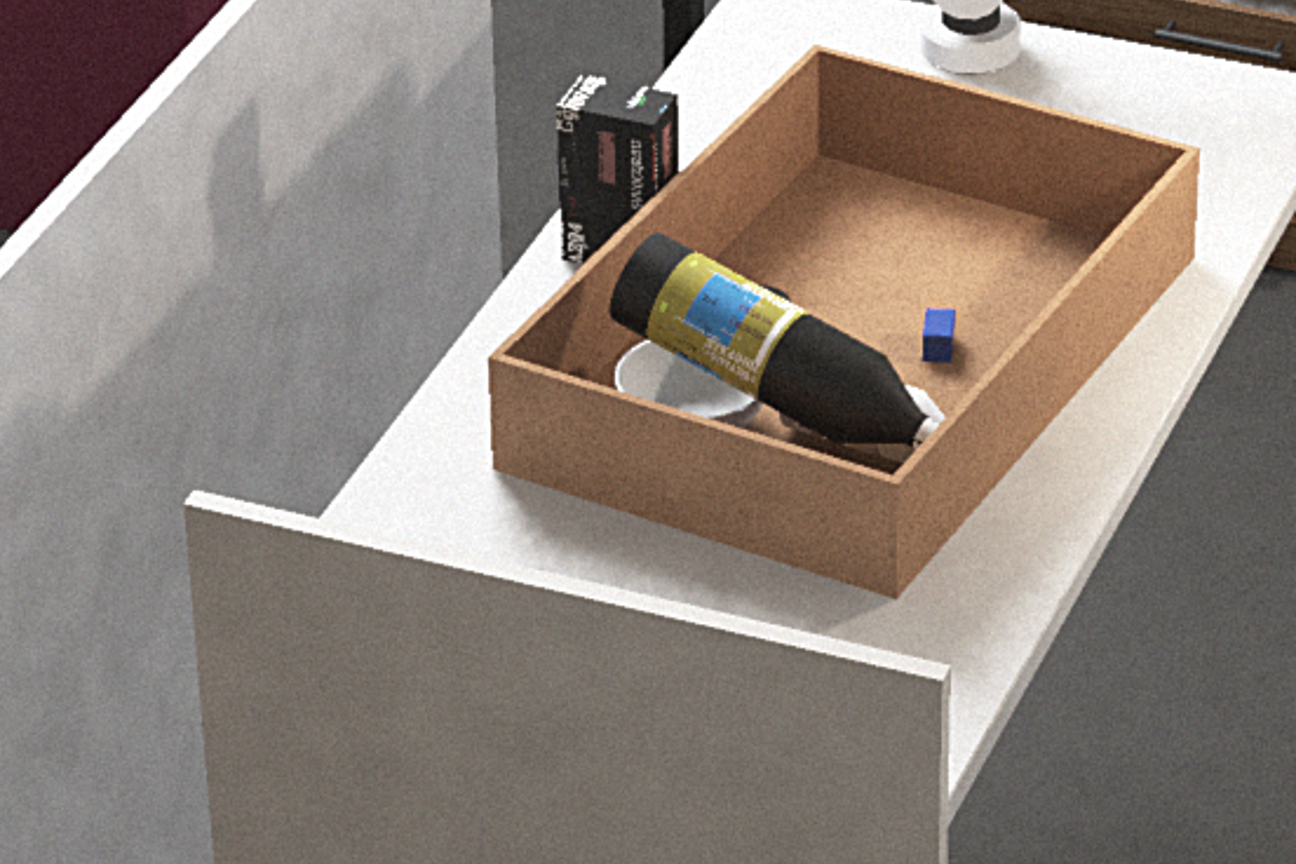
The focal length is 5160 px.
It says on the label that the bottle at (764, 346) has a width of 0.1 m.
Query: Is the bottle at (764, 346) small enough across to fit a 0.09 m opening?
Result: no
